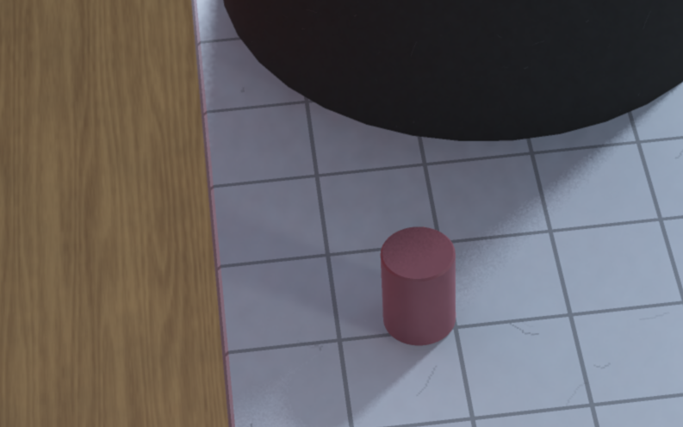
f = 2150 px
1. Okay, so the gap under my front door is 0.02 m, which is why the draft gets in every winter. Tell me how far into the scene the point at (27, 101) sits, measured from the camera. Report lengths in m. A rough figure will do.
about 1.8 m
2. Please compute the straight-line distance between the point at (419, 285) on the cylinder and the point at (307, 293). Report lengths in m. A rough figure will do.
about 0.05 m
